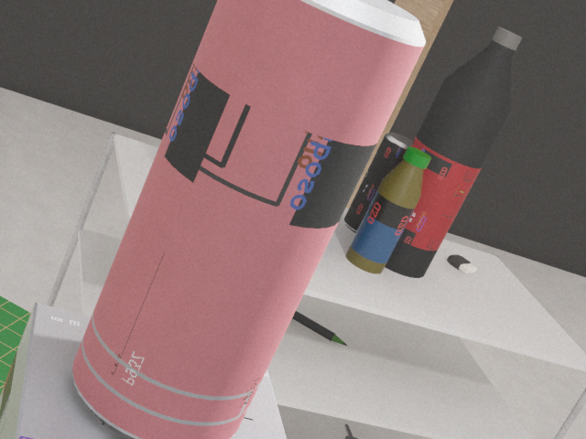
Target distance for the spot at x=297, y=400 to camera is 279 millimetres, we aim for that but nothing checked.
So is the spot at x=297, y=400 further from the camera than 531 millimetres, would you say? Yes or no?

yes

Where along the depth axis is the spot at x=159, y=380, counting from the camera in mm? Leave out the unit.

240

